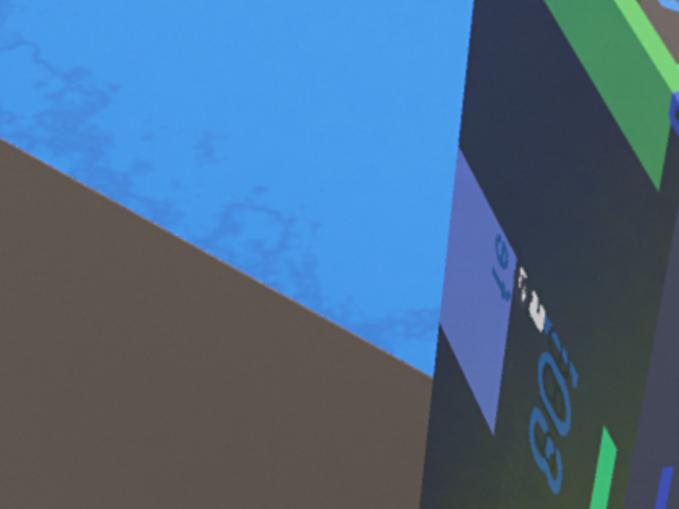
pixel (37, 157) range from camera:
40.9 cm
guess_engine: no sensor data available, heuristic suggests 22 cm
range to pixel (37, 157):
40.9 cm
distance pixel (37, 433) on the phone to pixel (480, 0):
16.9 cm
